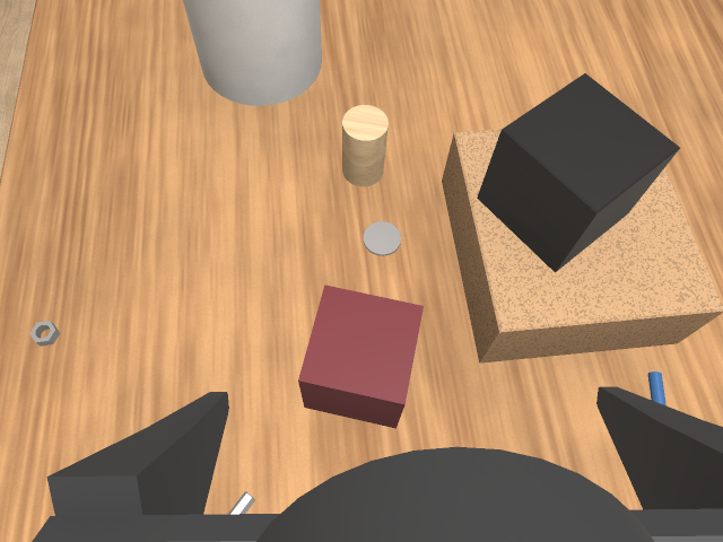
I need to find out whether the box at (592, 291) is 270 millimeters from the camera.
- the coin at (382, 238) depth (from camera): 294 millimeters.
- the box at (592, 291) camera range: 242 millimeters.
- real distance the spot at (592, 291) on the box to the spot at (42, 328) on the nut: 239 millimeters.
